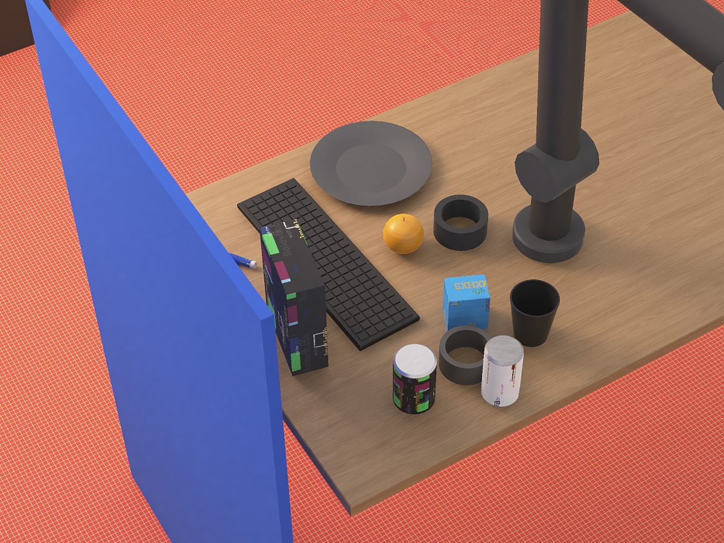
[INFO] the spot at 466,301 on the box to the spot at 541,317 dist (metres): 0.14
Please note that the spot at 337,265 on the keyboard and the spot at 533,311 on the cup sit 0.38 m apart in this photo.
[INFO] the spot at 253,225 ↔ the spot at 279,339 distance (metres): 0.3
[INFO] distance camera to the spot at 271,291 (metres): 2.6
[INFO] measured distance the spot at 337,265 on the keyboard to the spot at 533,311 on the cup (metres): 0.38
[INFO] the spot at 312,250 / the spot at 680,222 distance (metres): 0.72
